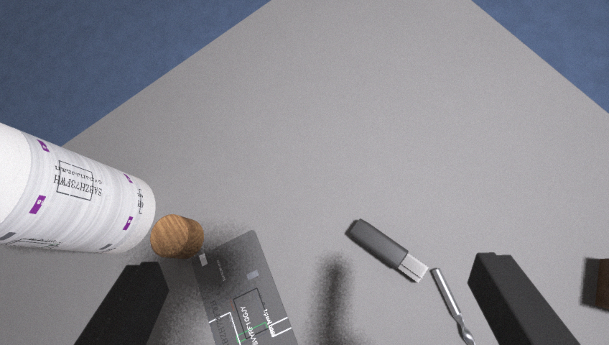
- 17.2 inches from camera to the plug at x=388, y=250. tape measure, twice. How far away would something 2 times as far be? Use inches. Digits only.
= 34.4
